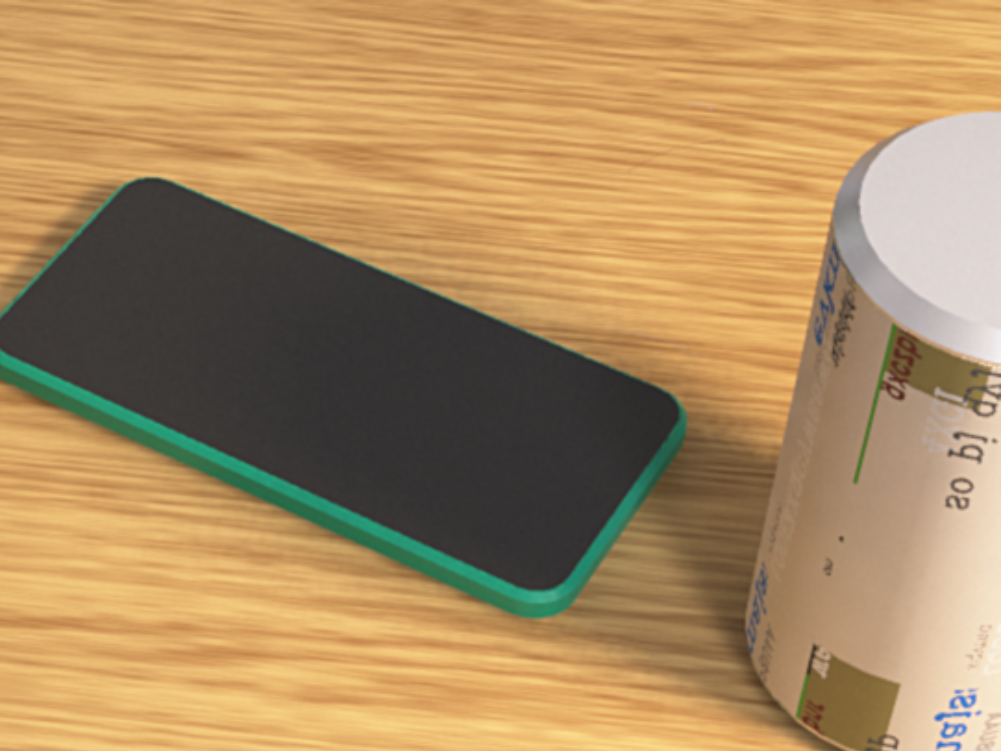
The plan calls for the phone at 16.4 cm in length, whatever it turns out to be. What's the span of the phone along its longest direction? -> approximately 14.7 cm
